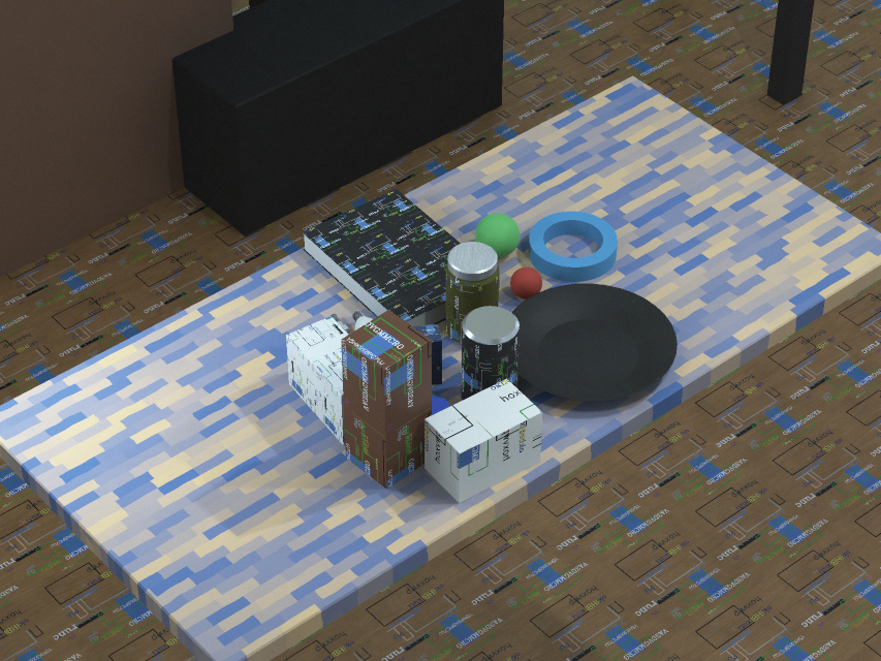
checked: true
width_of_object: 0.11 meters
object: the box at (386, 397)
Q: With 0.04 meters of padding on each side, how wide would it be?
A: That would be 0.19 meters.
